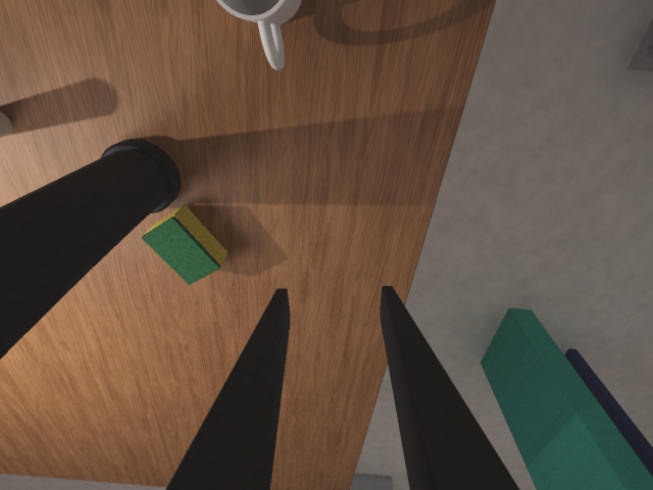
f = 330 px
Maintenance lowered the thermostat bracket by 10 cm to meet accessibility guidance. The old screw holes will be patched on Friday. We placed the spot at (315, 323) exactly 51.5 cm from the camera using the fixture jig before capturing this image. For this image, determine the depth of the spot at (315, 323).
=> Depth: 51.5 cm.
